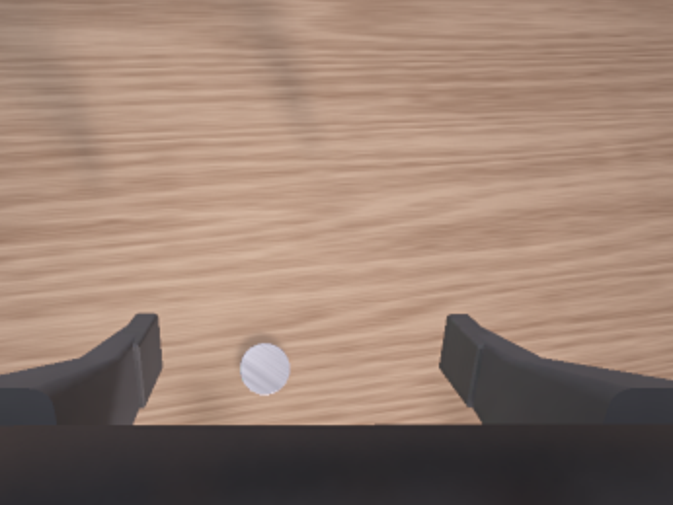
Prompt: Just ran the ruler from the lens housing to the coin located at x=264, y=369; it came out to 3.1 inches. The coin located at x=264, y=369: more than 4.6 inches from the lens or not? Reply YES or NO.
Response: NO

